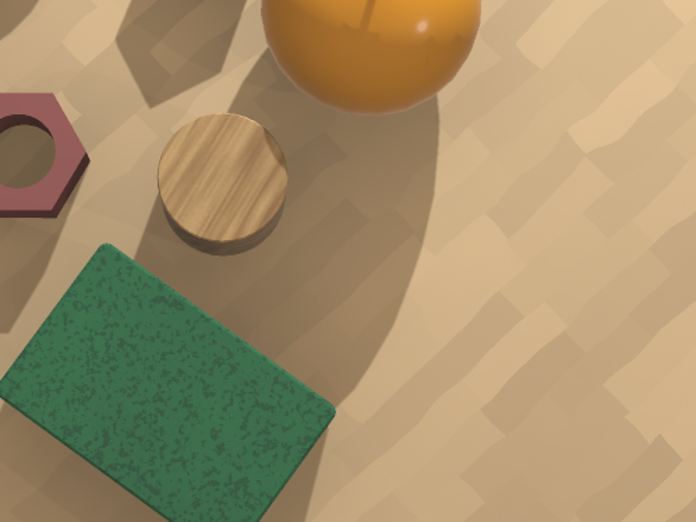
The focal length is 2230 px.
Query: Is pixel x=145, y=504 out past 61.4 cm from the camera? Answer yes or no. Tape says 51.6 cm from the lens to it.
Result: No
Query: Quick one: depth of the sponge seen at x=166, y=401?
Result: It's 51.8 cm away.
